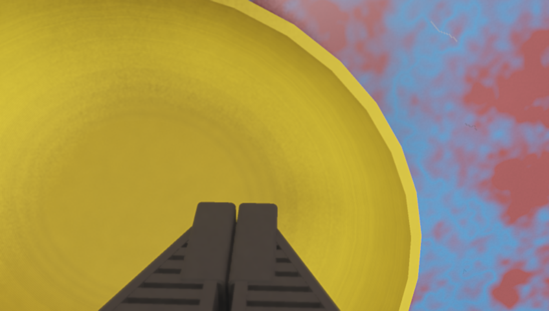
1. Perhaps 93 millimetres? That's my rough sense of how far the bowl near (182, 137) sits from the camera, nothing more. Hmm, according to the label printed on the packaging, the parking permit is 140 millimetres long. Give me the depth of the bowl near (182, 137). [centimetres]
17.7 cm.
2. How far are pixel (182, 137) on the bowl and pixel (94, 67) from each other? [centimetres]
3.5 cm.
